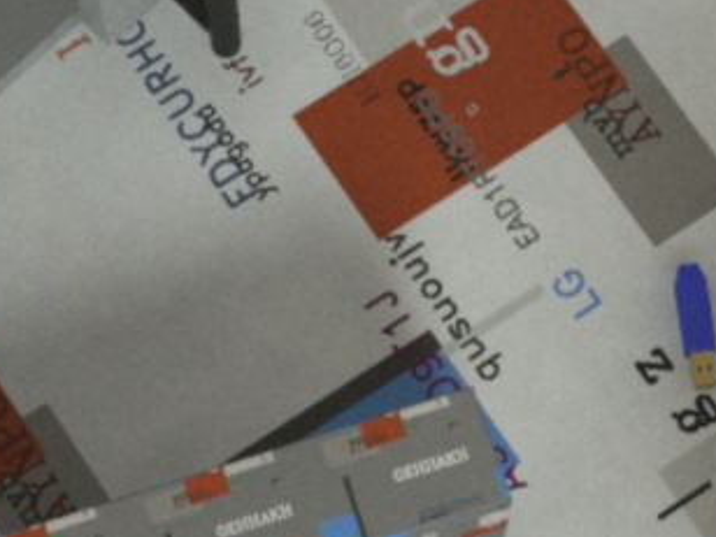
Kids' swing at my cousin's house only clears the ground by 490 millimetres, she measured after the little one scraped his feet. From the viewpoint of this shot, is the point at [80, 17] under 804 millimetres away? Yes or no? no
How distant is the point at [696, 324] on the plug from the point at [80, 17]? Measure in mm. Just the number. 244
